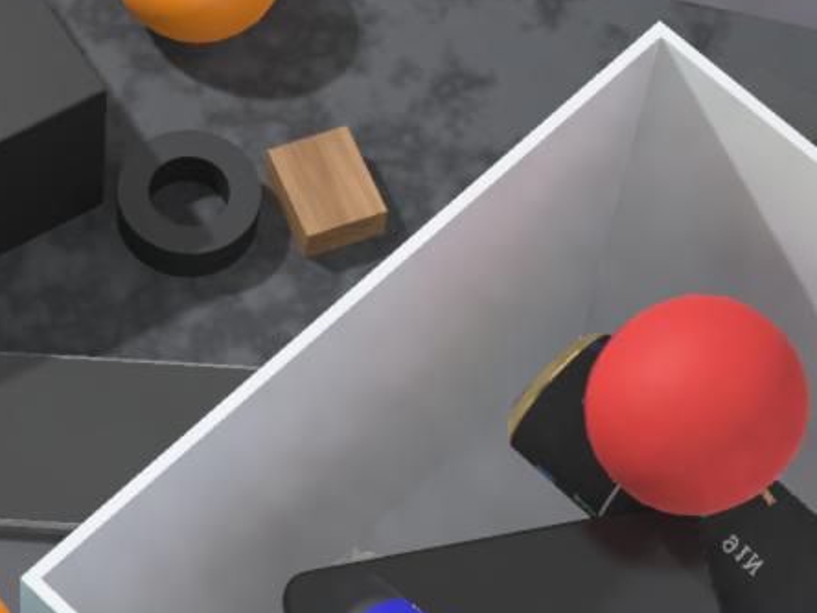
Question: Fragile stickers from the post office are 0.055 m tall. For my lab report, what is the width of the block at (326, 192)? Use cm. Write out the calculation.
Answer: Distance from the camera: about 149.8 cm
Endpoints: (284, 210), (366, 172)
Span in the image = sqrt((366 - 284)^2 + (210 - 172)^2) = 90 px
Focal length: about 3820 px
Physical span = distance from the camera * span in the image / focal length = 149.8 * 90 / 3820 = 3.5 cm
